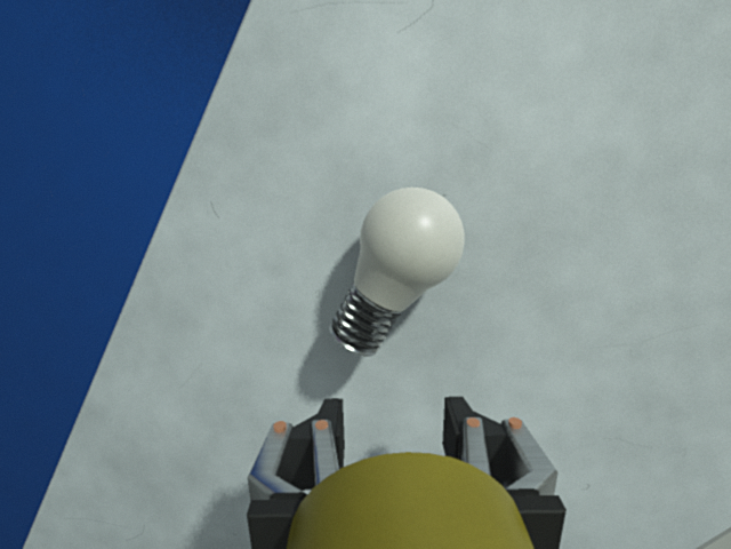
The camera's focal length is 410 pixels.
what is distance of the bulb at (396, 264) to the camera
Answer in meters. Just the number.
0.158
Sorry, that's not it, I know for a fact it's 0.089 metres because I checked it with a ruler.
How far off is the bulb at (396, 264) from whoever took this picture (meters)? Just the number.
0.089
